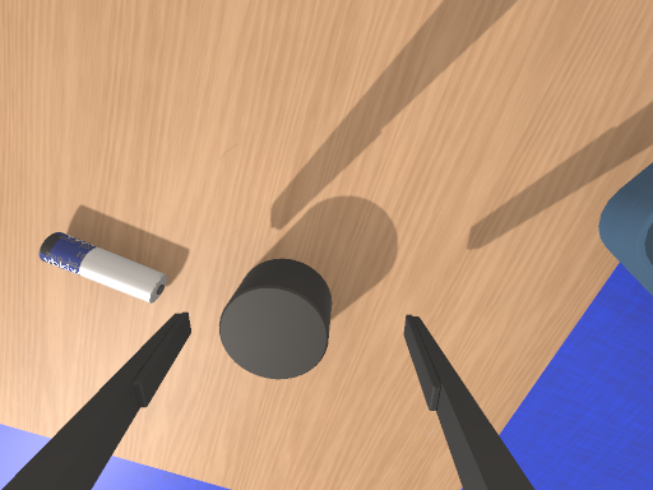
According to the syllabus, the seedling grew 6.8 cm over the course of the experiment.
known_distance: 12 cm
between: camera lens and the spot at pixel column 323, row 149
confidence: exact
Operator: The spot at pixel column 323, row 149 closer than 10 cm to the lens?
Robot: No
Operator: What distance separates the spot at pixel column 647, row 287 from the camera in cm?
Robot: 12.7 cm
